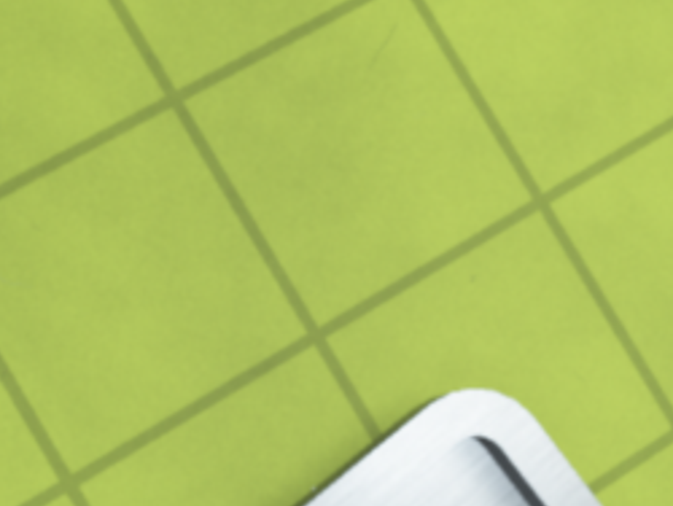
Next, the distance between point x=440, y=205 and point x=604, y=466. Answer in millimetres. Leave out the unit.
56

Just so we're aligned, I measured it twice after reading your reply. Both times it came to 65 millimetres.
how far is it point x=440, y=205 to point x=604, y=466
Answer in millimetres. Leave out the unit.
65

